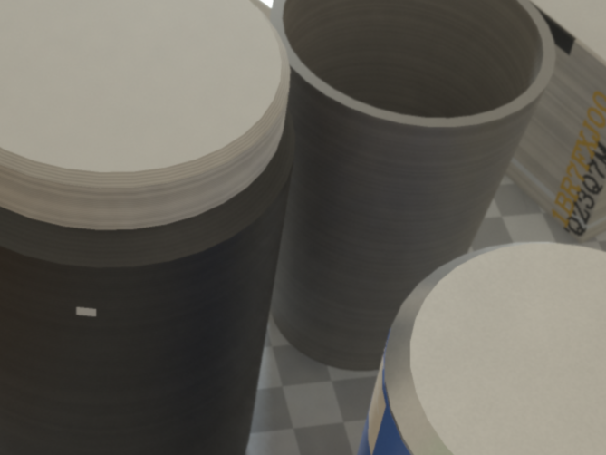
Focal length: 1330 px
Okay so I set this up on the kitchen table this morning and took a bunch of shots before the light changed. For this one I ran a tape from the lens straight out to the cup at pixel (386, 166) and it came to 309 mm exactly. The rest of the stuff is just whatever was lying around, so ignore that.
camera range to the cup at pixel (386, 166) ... 309 mm
